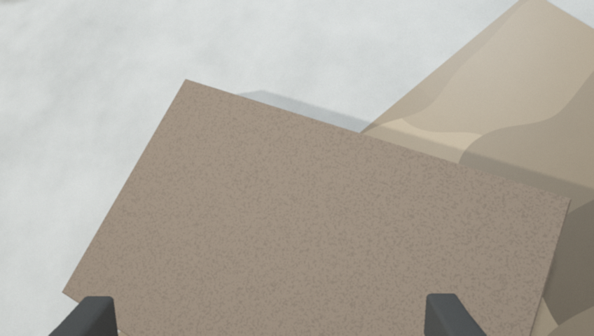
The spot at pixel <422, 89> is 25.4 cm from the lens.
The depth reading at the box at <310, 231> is 21.2 cm.
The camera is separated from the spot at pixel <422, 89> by 25.4 cm.
